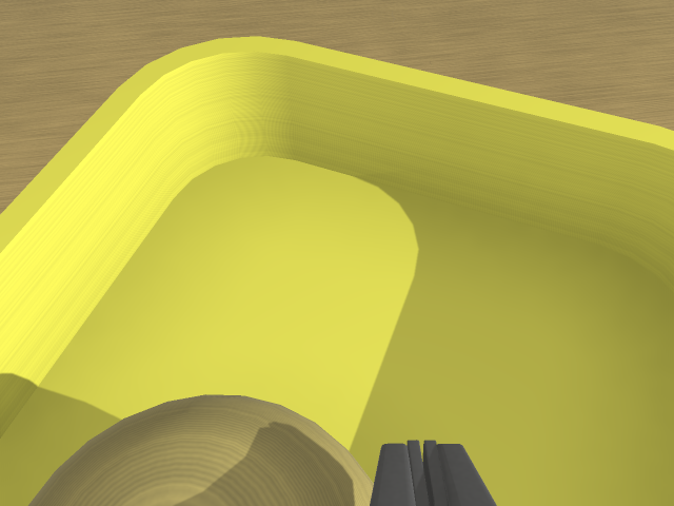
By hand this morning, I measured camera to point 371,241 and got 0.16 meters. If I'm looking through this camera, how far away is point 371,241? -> 0.16 meters
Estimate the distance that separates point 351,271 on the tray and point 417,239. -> approx. 0.02 meters
